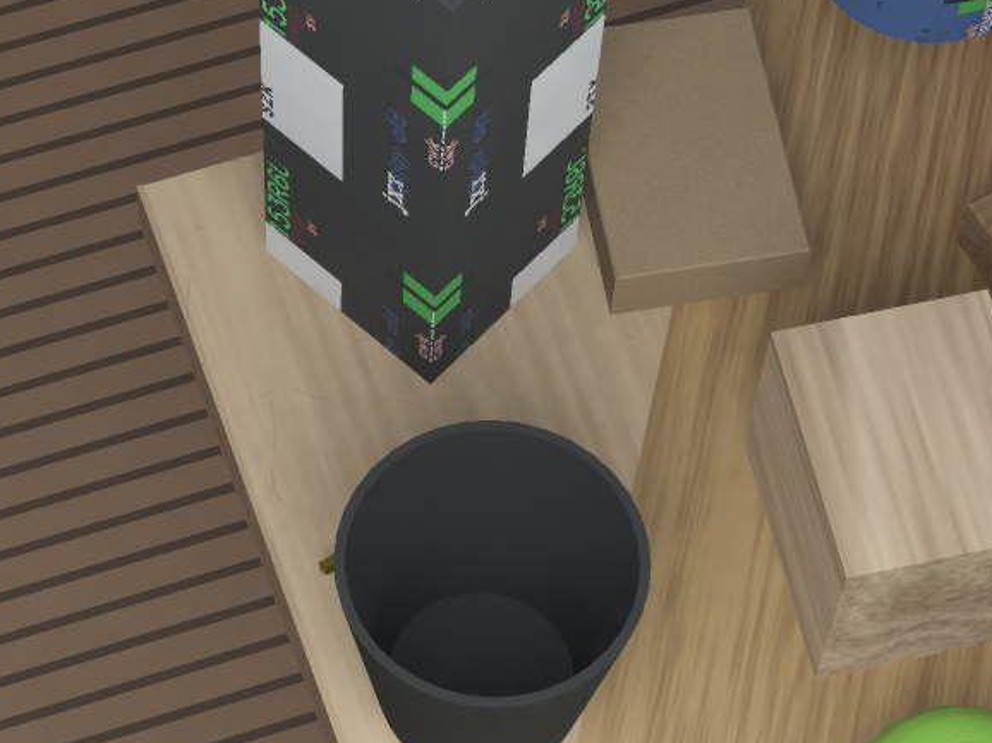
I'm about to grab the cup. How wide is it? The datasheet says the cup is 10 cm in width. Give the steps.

Actual size ≈ 10.0 cm (as stated)
There's nothing to calculate: the width is 10.0 cm.
